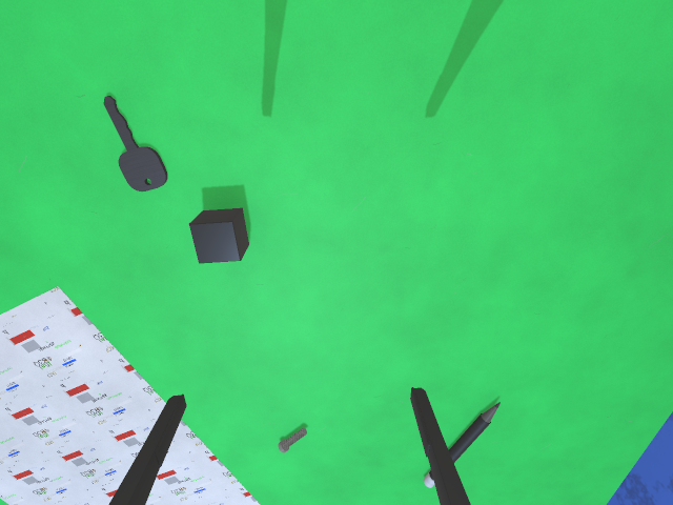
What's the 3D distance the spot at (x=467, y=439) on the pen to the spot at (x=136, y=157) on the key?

31.9 cm

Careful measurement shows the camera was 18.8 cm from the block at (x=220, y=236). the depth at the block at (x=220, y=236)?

18.8 cm

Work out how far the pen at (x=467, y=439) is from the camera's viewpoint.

27.7 cm

